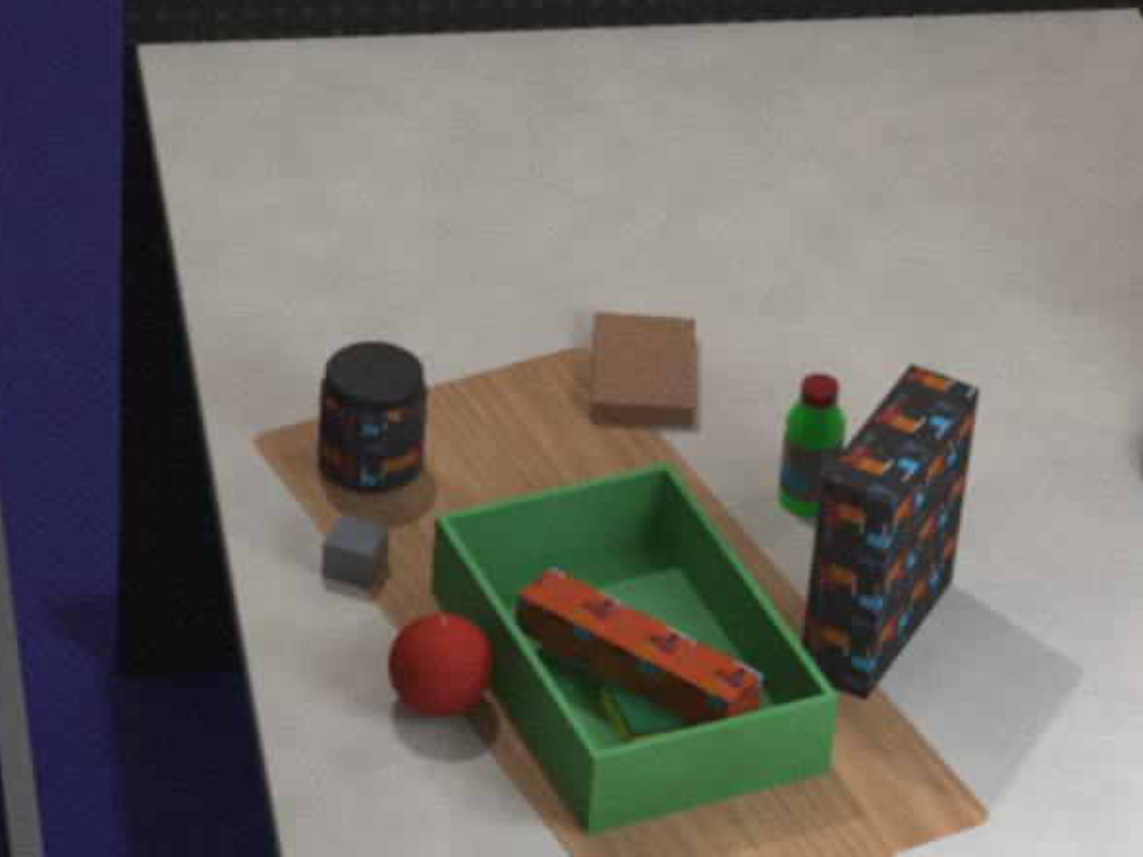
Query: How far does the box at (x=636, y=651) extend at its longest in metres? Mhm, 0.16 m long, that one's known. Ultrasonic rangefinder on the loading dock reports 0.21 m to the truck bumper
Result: 0.16
